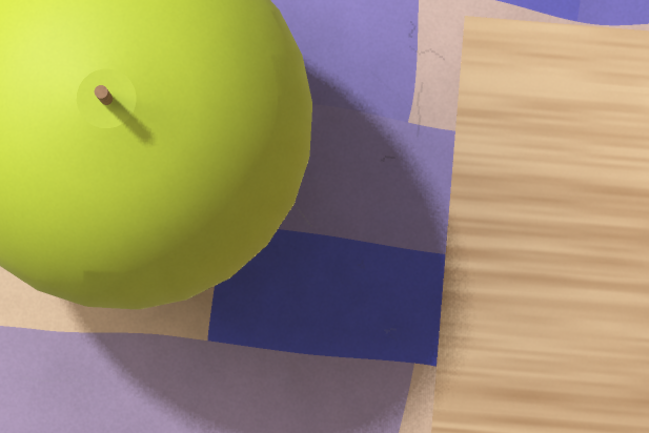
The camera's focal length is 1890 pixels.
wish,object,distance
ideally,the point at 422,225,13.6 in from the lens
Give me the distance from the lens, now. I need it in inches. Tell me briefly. Approximately 17.2 in.
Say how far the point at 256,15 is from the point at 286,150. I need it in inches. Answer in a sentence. My estimate is 1.1 in.
